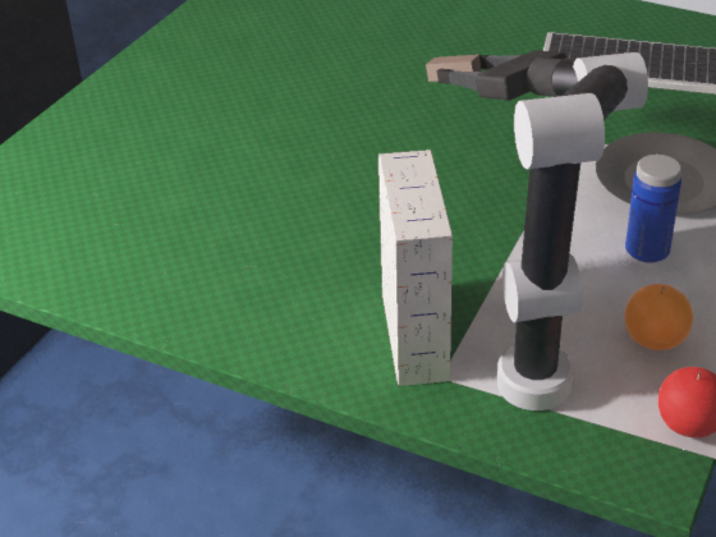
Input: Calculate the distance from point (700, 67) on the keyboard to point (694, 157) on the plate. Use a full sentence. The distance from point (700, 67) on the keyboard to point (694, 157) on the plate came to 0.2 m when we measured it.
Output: From point (700, 67) on the keyboard to point (694, 157) on the plate it is 0.2 m.
